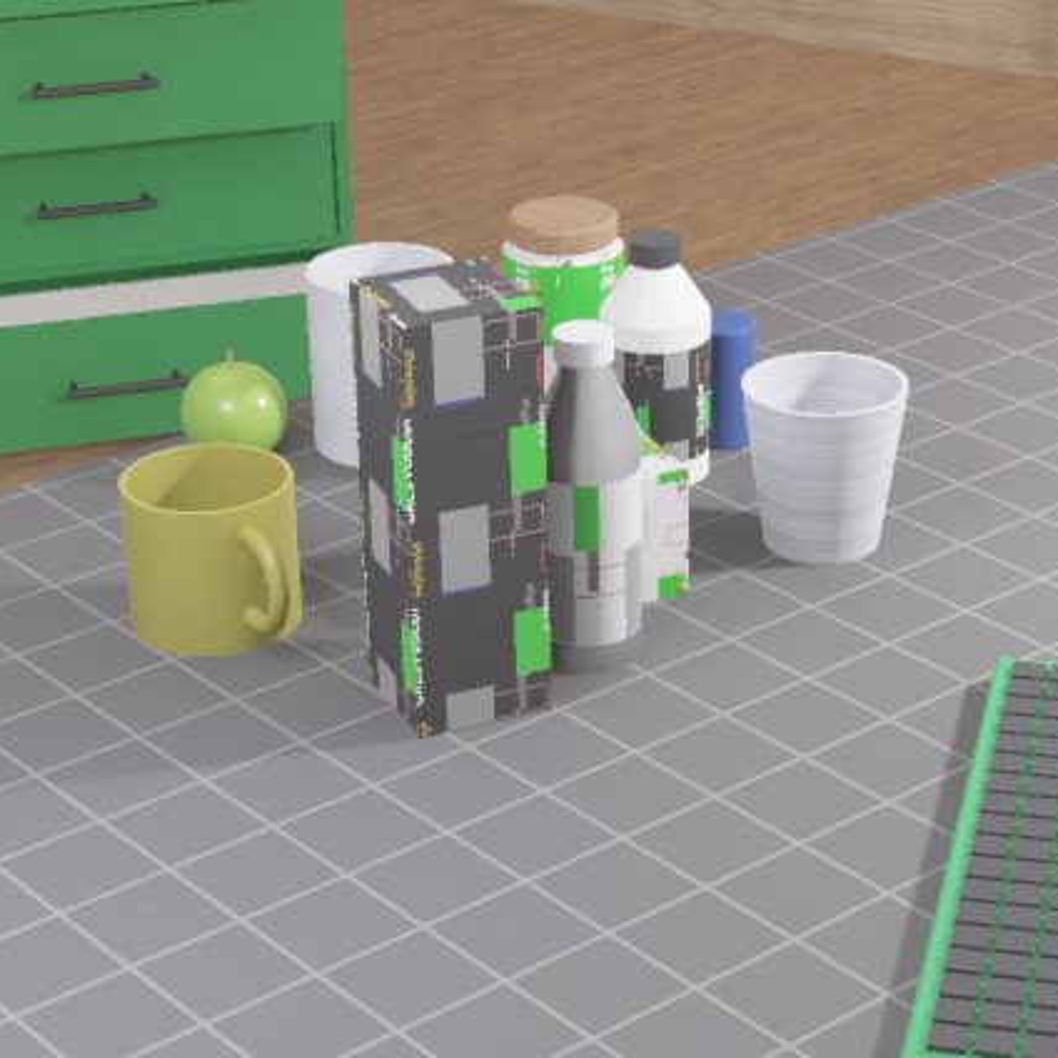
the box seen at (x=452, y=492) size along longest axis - 0.22 m
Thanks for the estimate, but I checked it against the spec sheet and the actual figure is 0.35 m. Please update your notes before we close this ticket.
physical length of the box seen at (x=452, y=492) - 0.35 m
